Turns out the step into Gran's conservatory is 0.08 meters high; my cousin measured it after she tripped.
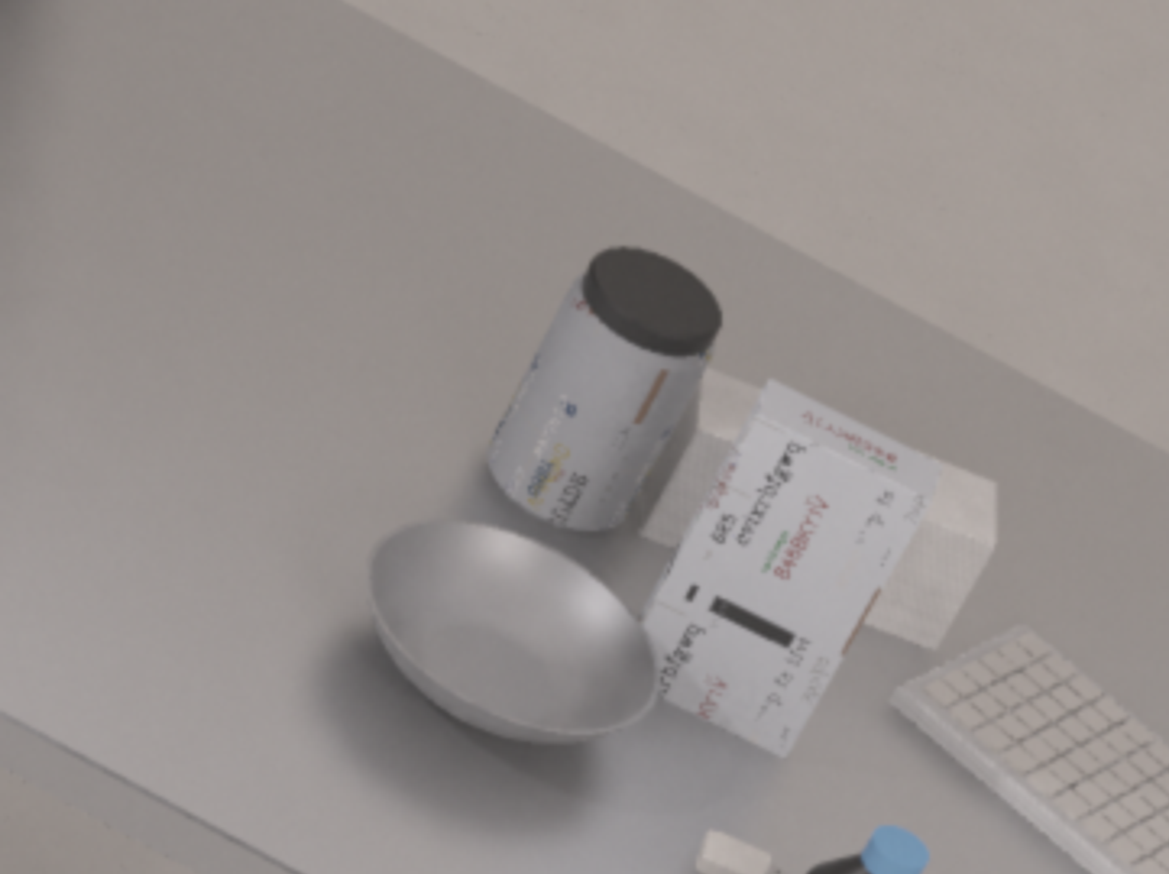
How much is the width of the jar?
Around 0.08 meters, I'd say.
